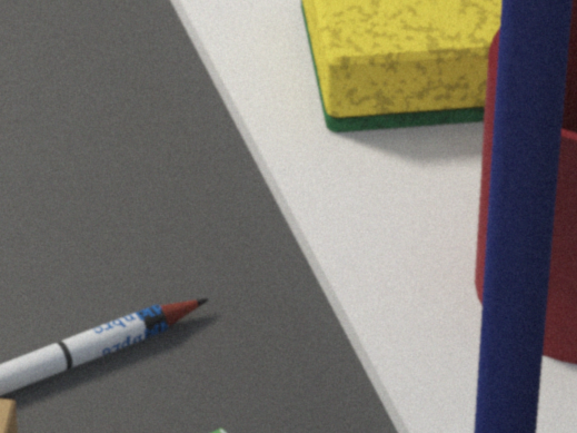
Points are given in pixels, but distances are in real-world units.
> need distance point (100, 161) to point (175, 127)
30 millimeters
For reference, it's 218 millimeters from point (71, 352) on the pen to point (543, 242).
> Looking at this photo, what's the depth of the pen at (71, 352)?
949 millimeters
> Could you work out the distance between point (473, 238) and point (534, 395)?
177 millimeters
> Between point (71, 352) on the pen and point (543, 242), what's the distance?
218 millimeters
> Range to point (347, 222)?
994 millimeters
